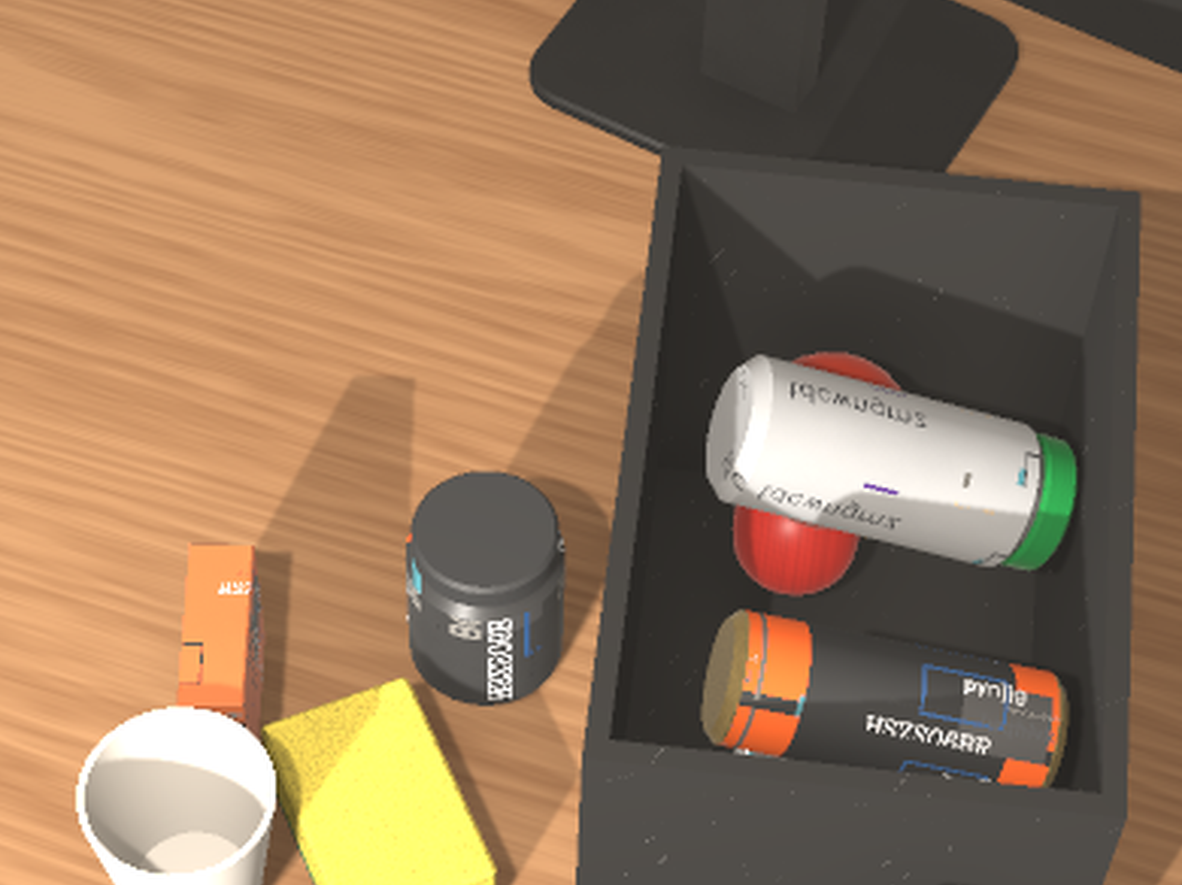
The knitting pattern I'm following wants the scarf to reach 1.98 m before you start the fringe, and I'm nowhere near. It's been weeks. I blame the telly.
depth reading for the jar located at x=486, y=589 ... 1.3 m
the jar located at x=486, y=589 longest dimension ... 0.11 m
